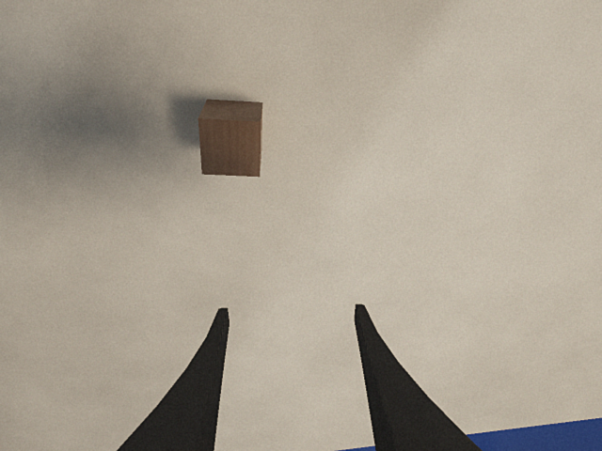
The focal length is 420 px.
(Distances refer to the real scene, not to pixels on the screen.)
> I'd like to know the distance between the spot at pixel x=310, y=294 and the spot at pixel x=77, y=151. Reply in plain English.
Between the spot at pixel x=310, y=294 and the spot at pixel x=77, y=151, the distance is 5.1 inches.
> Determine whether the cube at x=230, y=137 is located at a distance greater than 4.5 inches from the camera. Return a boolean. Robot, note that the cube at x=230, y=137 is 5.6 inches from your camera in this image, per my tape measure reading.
True.
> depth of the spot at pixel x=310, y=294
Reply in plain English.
Relative to the camera, the spot at pixel x=310, y=294 sits at a depth of 8.4 inches.
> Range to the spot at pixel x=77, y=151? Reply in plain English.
Along the camera's viewing axis, the spot at pixel x=77, y=151 is 6.5 inches out.
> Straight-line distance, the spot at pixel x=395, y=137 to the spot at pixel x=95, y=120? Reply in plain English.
Taking depth into account, the spot at pixel x=395, y=137 and the spot at pixel x=95, y=120 are 4.6 inches apart.
